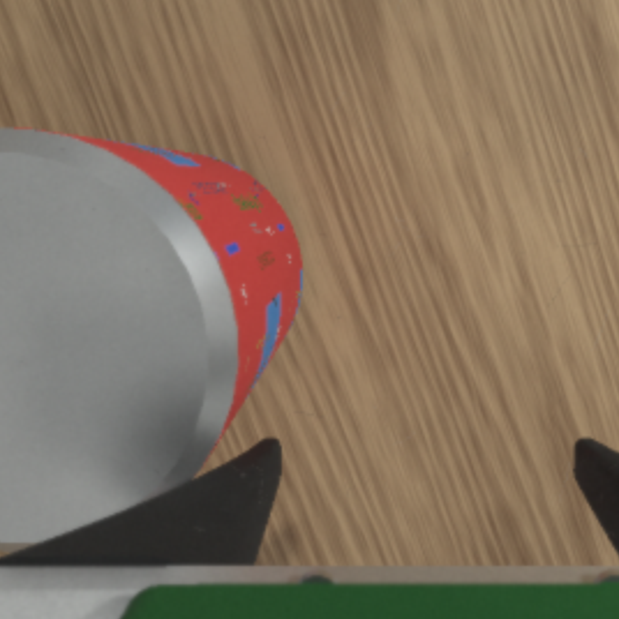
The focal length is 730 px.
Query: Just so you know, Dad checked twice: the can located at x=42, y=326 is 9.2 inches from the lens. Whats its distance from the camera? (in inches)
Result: 9.2 inches
